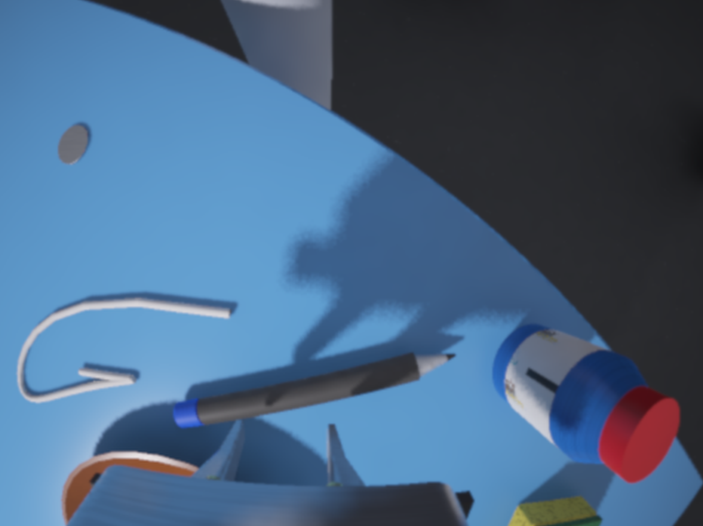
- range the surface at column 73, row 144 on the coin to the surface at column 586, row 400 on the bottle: 259 mm
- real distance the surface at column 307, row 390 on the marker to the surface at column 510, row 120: 1155 mm
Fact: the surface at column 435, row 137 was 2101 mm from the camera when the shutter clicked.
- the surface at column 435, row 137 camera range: 2101 mm
